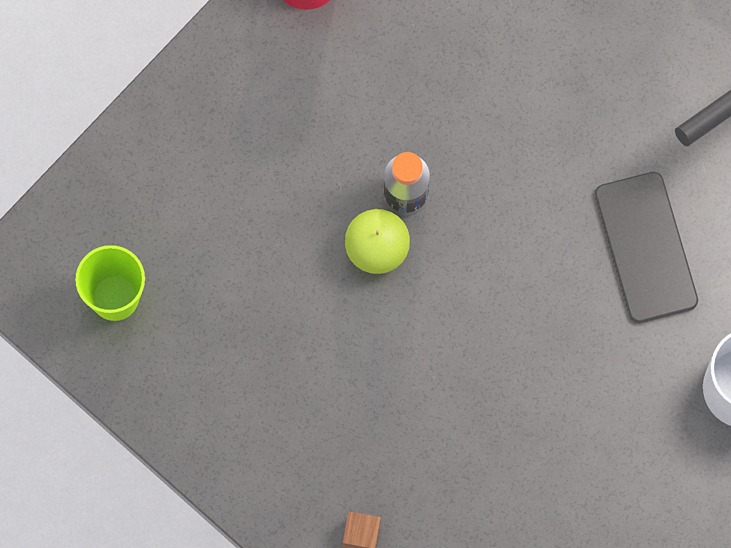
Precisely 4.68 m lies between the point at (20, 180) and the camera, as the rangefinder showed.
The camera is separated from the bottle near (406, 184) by 3.77 m.
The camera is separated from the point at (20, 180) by 4.68 m.
